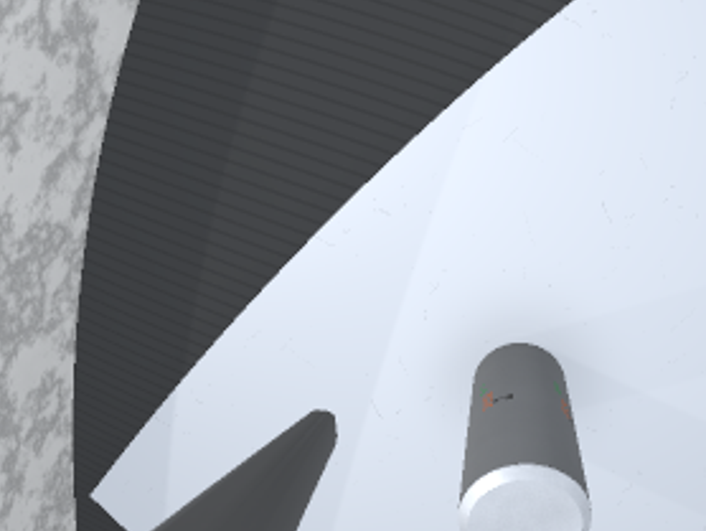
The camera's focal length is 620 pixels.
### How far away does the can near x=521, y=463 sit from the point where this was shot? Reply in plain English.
It's 0.216 metres away.

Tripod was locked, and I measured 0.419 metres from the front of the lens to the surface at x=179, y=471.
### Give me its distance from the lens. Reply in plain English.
Based on your figure, 0.419 metres.

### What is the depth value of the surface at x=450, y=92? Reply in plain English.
That's 0.315 metres.

